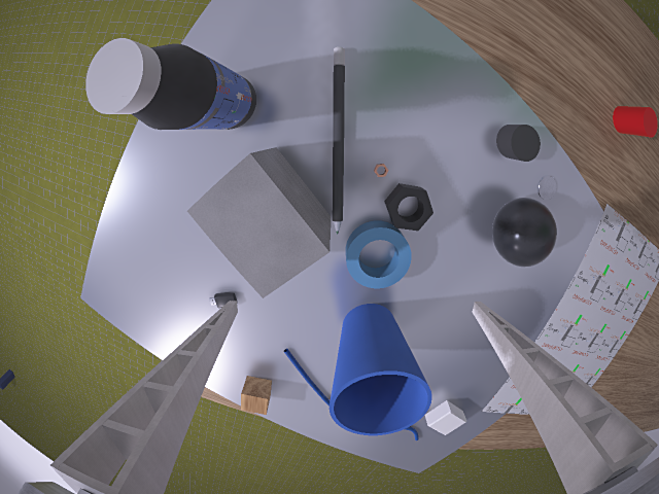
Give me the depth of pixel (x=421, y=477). About 167 cm.
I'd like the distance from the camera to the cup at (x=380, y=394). About 23.5 cm.
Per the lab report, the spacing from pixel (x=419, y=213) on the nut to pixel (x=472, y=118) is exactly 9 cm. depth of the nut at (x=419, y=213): About 23.4 cm.
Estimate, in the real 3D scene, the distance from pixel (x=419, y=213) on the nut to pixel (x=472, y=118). 9 cm.
